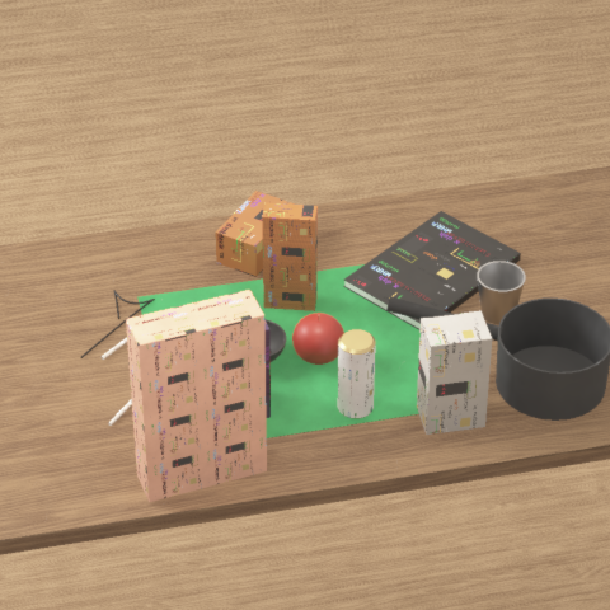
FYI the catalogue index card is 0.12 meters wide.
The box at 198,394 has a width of 0.18 meters.
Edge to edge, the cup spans 0.07 meters.
